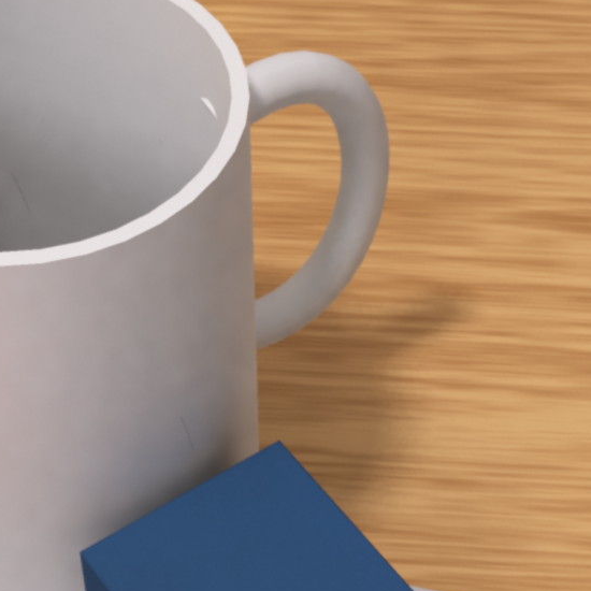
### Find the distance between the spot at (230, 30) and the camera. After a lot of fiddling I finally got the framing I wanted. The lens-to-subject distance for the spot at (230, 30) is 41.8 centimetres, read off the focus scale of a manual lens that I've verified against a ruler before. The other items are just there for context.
41.8 centimetres

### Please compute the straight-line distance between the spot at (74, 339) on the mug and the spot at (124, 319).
0.7 centimetres

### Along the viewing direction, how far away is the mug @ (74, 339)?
25.9 centimetres

